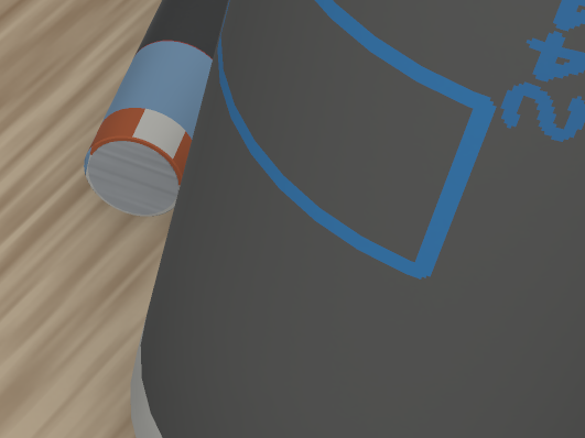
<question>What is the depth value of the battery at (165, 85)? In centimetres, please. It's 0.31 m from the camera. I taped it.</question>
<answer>31 centimeters</answer>
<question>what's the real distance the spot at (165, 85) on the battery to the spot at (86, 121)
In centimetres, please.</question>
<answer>~1.8 centimeters</answer>
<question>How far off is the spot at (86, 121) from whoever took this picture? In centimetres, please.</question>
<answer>~32.3 centimeters</answer>
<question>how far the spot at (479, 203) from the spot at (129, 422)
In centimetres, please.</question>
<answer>~8.5 centimeters</answer>
